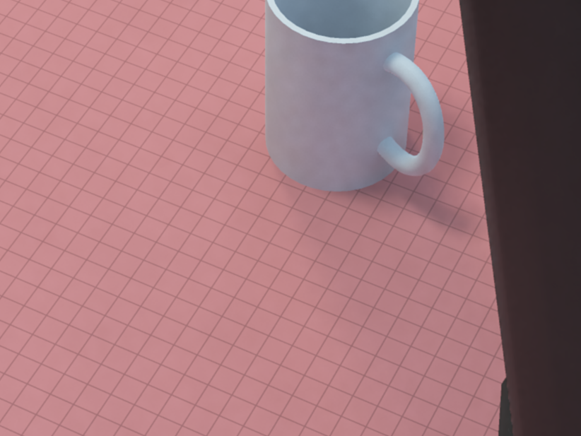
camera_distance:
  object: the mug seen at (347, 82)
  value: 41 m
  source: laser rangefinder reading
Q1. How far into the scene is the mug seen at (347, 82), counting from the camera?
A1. That 41 m doesn't fit this picture. I'd estimate 0.841 m.

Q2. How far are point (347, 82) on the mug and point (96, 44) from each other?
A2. ~0.182 m

